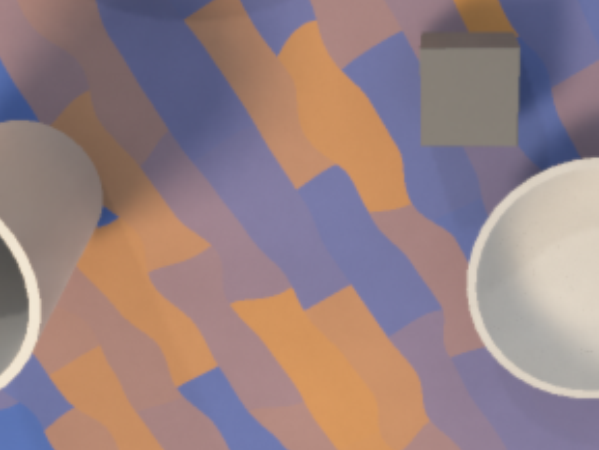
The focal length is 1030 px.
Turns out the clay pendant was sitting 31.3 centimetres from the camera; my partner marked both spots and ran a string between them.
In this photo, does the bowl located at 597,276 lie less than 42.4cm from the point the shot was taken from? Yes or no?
yes
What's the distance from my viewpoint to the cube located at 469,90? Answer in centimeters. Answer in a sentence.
The depth is 31.5cm.
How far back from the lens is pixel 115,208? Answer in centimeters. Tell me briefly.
37.5cm.
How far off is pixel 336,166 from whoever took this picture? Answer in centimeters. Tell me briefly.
Close to 36cm.
